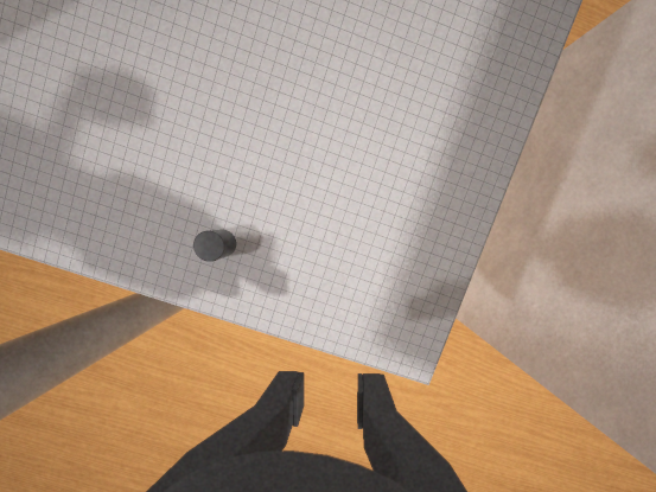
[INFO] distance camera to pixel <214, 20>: 20.6 centimetres
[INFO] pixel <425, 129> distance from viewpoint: 21 centimetres
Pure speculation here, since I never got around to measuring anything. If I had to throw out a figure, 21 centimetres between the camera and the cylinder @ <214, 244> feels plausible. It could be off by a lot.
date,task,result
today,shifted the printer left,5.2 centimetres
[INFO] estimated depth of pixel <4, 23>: 20.7 centimetres
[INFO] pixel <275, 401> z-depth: 10.6 centimetres
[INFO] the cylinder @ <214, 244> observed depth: 19.3 centimetres
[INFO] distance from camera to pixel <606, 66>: 43.8 centimetres
